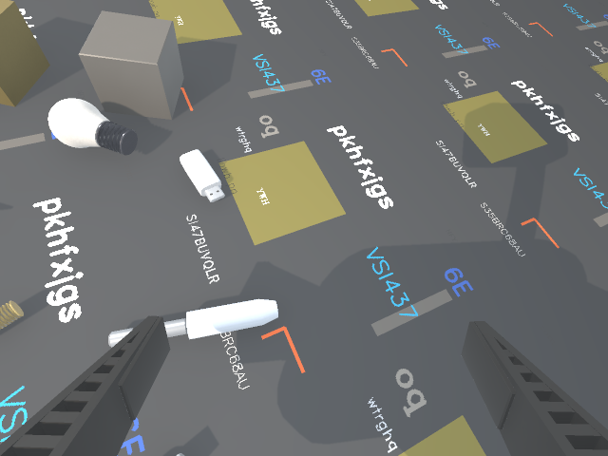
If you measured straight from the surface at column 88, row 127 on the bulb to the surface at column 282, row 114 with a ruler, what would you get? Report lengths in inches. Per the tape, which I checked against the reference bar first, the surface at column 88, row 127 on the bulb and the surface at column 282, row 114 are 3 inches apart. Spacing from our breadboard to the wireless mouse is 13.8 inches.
3 inches
